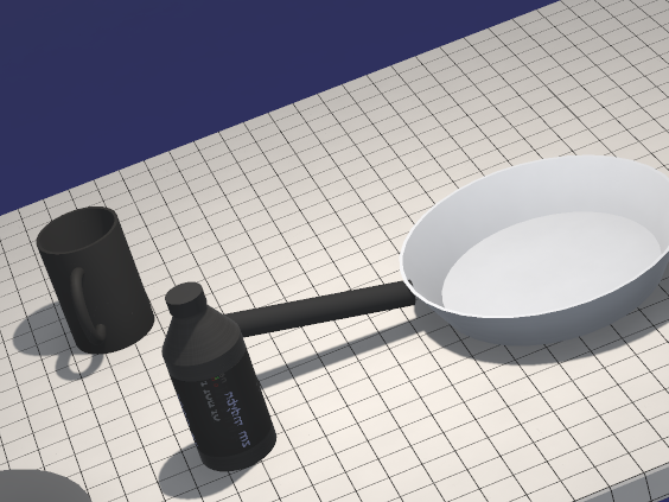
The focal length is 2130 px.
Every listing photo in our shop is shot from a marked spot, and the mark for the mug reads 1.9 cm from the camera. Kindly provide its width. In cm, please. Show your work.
1.9 cm can't be right, so I'll go by the picture.
Depth ≈ 185.8 cm
Edge pixels: (56, 295), (135, 266)
Apparent size = √((135 − 56)² + (295 − 266)²) = 84 px
Real size = depth × apparent size ÷ focal length = 185.8 × 84 ÷ 2130 = 7.3 cm
